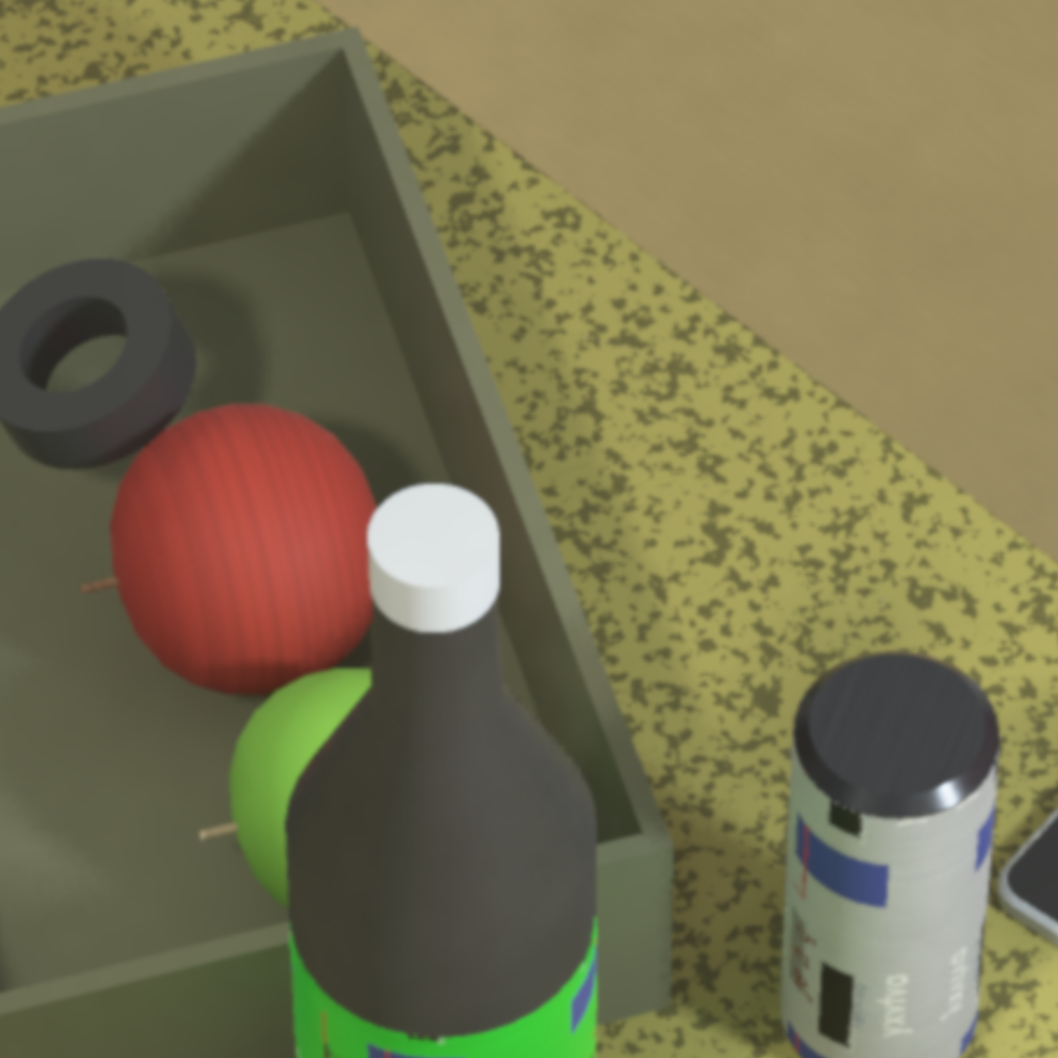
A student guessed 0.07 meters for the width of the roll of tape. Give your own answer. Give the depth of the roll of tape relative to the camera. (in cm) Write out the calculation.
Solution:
True span ≈ 5.7 cm
Edges: (1, 421), (173, 306)
Span in pixels = √((173 - 1)² + (421 - 306)²) = 207 px
Focal length ≈ 7140 px
Depth = focal length · true span / span in pixels = 7140 · 5.7 / 207 = 196.6 cm
